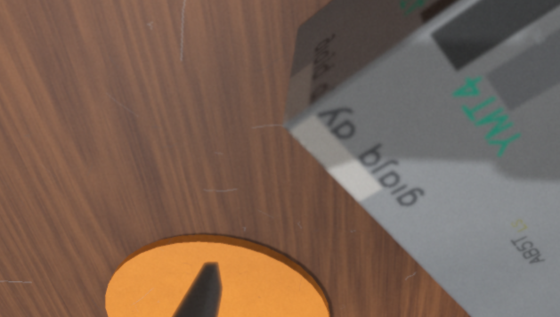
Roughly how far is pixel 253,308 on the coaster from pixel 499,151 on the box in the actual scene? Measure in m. Approximately 0.14 metres
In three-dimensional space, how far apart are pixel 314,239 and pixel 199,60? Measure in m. Approximately 0.08 metres
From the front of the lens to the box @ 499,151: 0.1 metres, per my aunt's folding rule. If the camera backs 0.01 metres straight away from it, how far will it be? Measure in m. 0.11 metres
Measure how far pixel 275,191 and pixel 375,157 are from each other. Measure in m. Approximately 0.08 metres
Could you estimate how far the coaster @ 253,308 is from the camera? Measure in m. Approximately 0.21 metres
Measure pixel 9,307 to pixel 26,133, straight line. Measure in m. Approximately 0.1 metres
